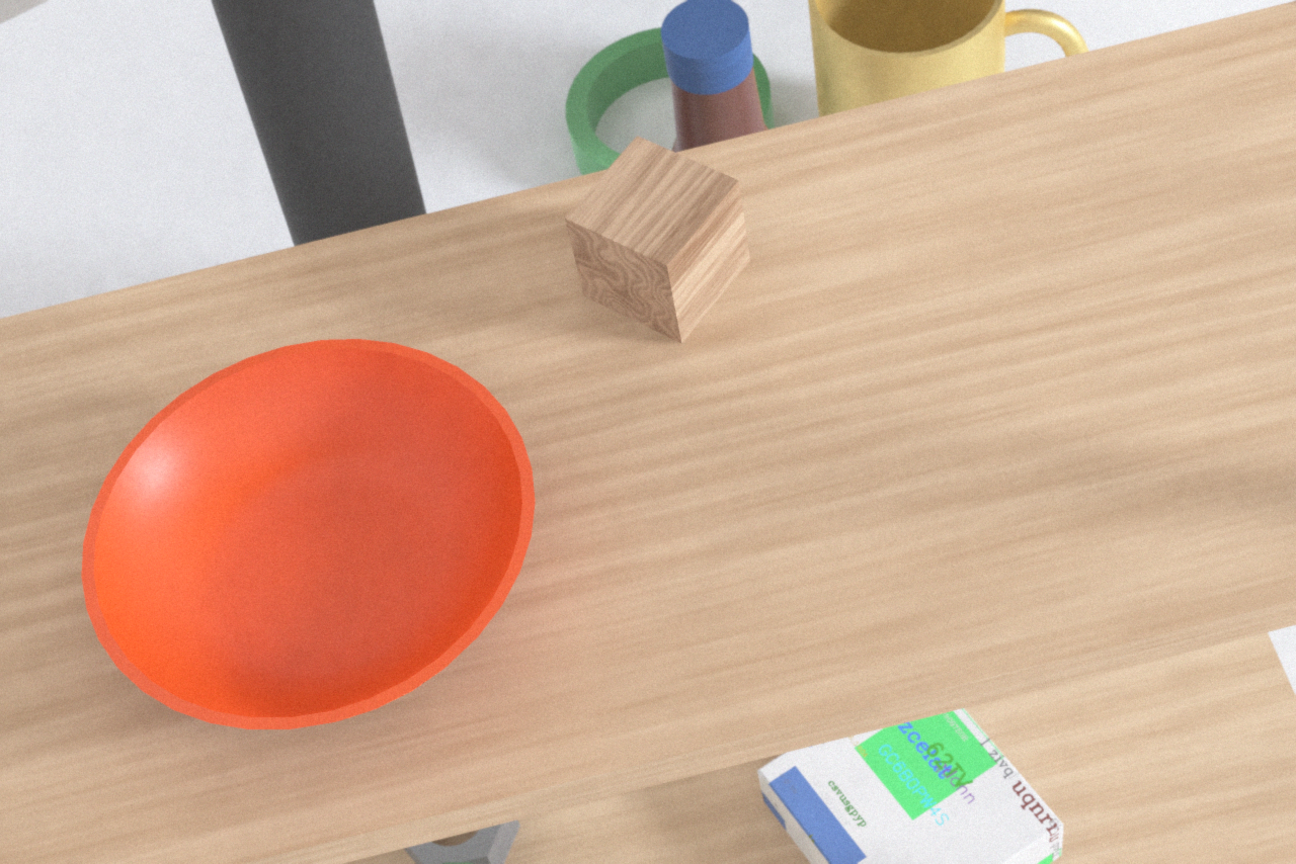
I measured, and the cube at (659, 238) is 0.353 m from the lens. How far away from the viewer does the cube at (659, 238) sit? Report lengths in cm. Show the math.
Depth = 35.3 cm (as stated)
Answer: 35.3 cm
